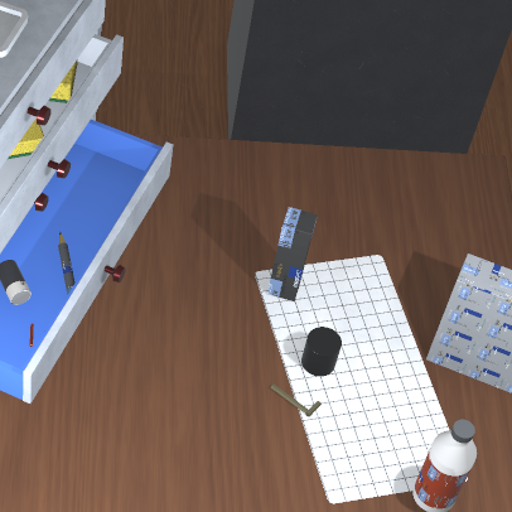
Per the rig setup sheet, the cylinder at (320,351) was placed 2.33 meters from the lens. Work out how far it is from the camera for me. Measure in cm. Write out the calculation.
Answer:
Depth = 233.0 cm (given)
Answer: 233.0 cm
